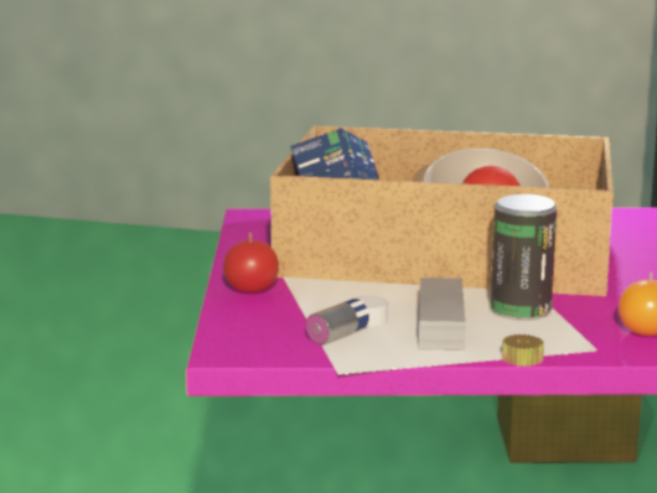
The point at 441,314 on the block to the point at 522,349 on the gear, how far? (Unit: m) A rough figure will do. 0.1 m
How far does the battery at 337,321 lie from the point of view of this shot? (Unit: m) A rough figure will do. 1.4 m
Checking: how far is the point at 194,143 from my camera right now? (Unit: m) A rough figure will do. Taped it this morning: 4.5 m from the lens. 4.5 m
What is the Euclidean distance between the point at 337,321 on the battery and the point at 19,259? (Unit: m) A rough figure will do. 3.1 m
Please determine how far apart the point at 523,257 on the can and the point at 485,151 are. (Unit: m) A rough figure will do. 0.3 m
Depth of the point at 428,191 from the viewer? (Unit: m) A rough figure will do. 1.5 m
